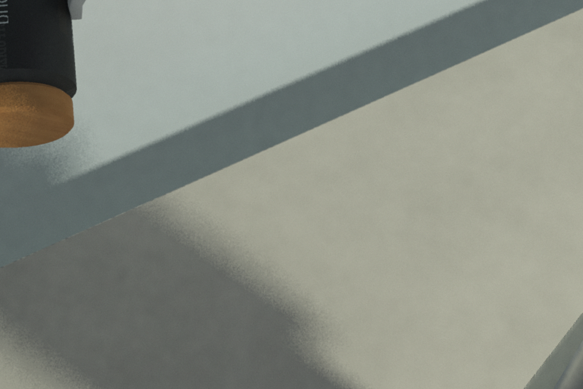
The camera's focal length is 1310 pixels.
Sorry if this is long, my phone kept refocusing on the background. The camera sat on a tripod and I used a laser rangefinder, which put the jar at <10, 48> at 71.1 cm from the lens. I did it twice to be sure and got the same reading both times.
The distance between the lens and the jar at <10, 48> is 71.1 cm.
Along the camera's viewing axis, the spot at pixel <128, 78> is 102.7 cm out.
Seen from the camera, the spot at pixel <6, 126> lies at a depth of 72.7 cm.
